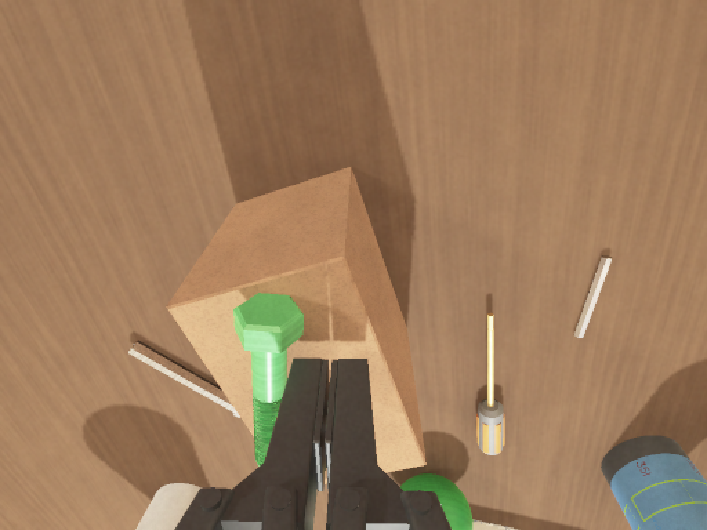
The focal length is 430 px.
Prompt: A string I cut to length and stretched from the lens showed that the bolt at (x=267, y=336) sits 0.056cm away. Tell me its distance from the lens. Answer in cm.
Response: That 0.056cm doesn't fit this picture. I'd estimate 12.4cm.

